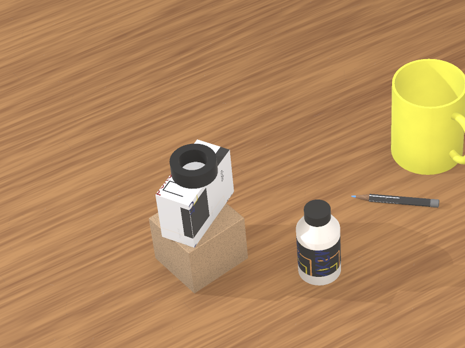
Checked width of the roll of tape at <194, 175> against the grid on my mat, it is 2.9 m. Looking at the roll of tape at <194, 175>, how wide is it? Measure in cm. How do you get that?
2.9 m can't be right, so I'll go by the picture.
Depth ≈ 153.9 cm
Edge pixels: (170, 169), (216, 162)
Apparent size = √((216 - 170)² + (169 - 162)²) = 47 px
Focal length ≈ 1410 px
True size = depth · apparent size / focal length = 153.9 · 47 / 1410 = 5.1 cm
